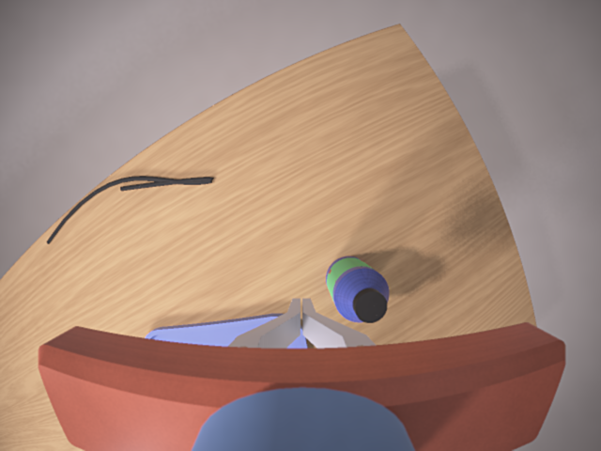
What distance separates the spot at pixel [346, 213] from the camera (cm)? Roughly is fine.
37
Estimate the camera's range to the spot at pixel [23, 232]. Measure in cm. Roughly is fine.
103
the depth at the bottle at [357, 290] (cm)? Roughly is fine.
26
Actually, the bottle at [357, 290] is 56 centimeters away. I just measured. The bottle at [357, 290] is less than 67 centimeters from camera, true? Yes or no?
Yes.
